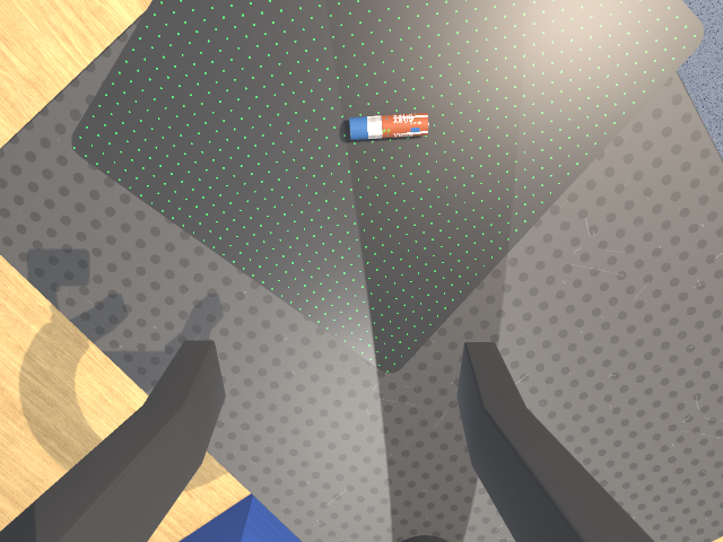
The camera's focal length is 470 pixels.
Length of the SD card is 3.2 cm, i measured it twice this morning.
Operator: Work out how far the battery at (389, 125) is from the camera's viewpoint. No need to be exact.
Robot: 39 cm.
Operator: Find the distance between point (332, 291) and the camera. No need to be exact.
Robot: 45 cm.
